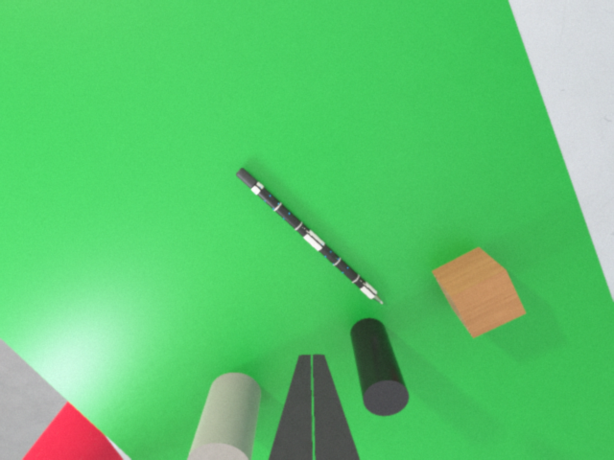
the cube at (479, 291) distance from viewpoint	9 inches
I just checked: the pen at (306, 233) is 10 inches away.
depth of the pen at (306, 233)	10 inches
